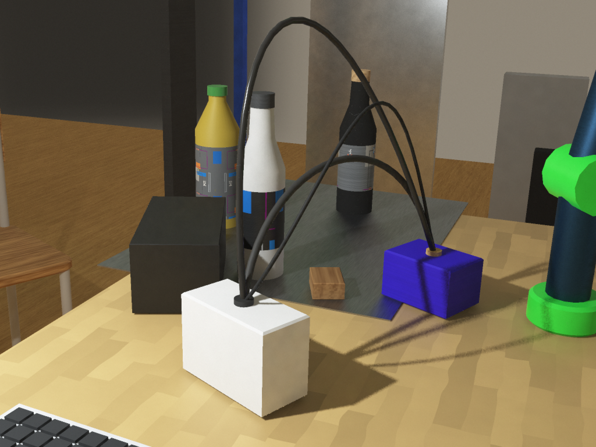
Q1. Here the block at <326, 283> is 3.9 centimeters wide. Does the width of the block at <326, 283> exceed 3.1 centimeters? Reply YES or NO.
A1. YES

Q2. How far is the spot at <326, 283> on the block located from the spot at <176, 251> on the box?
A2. about 17 centimeters

